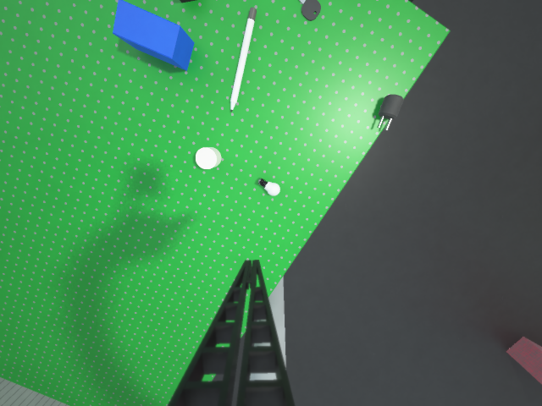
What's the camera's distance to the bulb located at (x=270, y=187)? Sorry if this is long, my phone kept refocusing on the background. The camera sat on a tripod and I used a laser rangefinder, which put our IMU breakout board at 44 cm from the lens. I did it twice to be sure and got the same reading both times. 37.1 cm
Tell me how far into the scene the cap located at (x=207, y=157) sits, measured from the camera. 35.2 cm
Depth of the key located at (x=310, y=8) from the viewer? 31.7 cm
